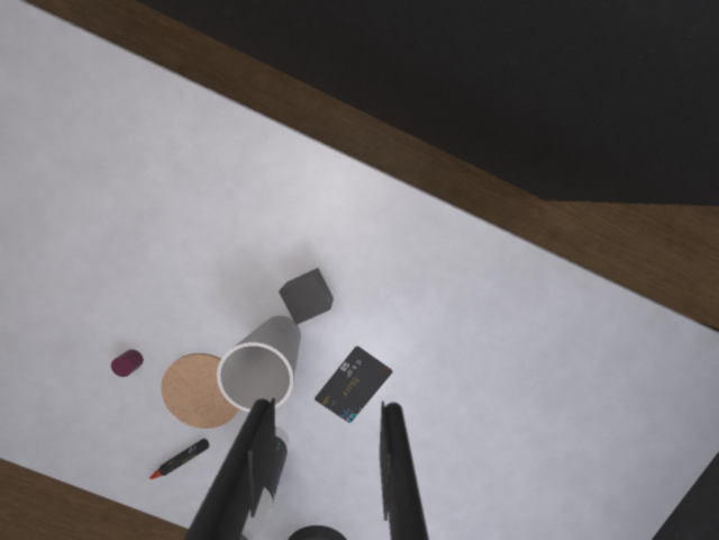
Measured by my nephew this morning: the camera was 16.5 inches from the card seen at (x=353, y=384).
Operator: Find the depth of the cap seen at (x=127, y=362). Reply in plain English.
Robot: 15.5 inches.
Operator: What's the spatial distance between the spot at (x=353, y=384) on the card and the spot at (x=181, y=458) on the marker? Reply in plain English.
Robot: I get 8.8 inches.
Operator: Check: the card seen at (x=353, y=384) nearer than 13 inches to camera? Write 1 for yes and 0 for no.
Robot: 0
